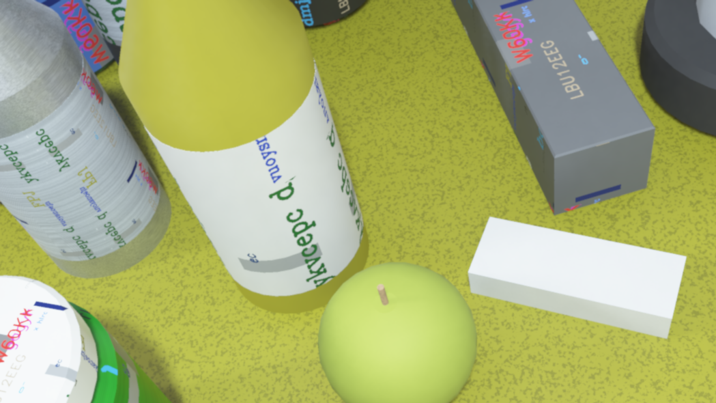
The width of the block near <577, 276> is 3.4 cm.
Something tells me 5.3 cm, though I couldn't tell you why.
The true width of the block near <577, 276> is 3.4 cm.
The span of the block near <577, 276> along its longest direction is 8.2 cm.
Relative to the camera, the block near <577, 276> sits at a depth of 33 cm.
